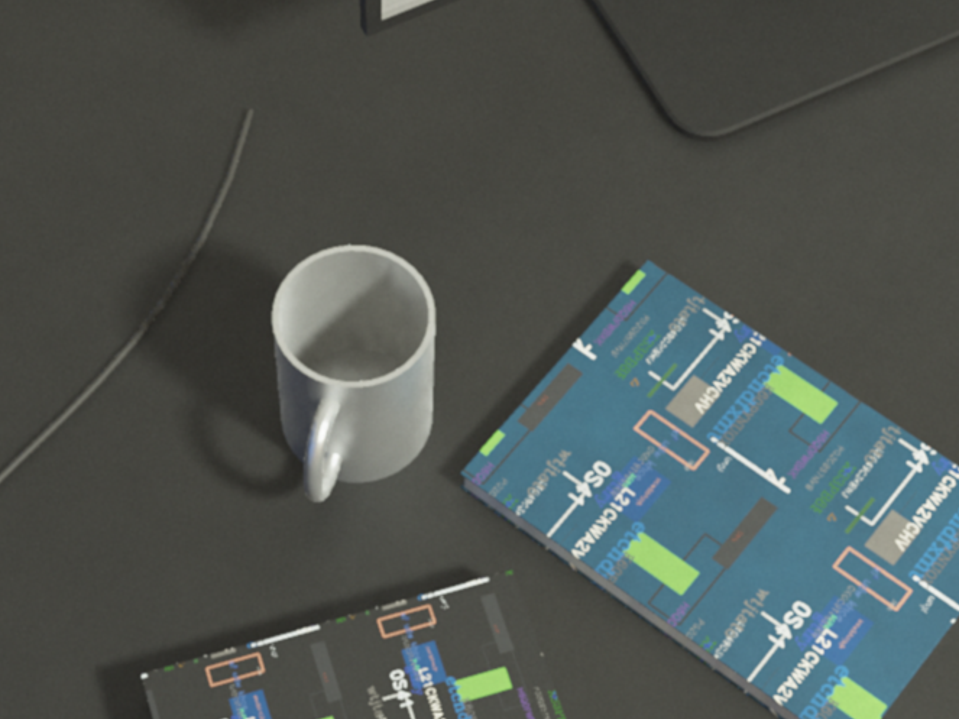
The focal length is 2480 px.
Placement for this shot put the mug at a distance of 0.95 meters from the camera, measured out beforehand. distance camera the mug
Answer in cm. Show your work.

Distance from the camera ≈ 95.0 cm (as stated)
So the depth is 95.0 cm.
